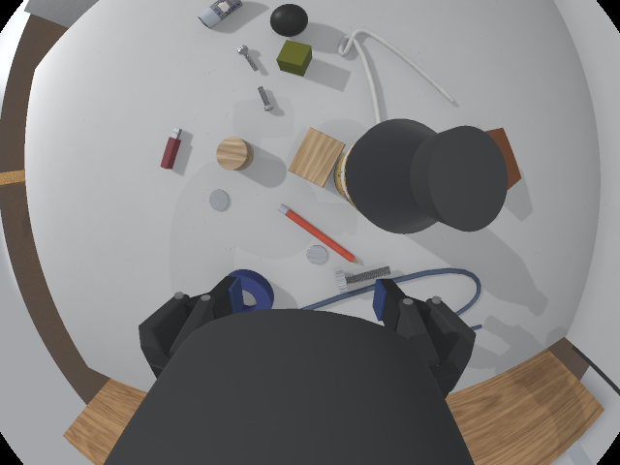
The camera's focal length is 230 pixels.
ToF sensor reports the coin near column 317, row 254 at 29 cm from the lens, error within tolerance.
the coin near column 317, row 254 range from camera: 29 cm
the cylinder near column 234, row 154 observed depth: 24 cm
